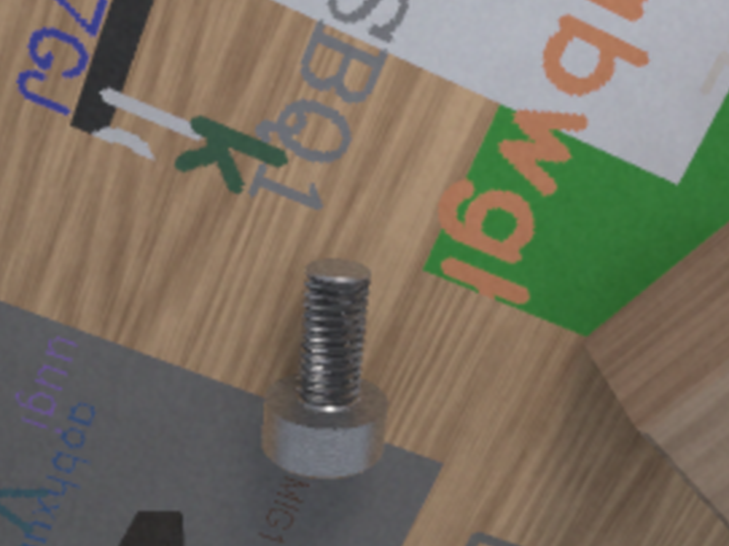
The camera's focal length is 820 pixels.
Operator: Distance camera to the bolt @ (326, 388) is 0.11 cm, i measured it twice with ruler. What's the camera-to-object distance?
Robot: About 19.6 cm, going by the photo. Is 0.11 cm a typo?
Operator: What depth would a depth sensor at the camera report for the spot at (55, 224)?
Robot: 20.6 cm
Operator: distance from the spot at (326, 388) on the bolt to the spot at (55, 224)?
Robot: 7.8 cm
